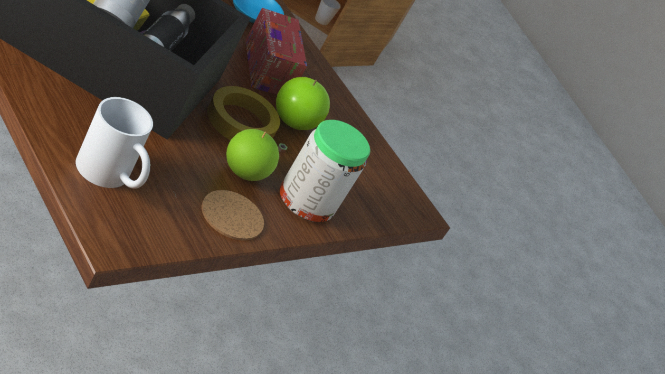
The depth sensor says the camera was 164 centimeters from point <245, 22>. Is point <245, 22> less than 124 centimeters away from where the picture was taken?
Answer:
no
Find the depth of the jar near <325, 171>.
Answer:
Depth: 151 centimeters.
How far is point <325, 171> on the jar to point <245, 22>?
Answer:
I get 28 centimeters.
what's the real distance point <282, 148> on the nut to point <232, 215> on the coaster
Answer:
19 centimeters
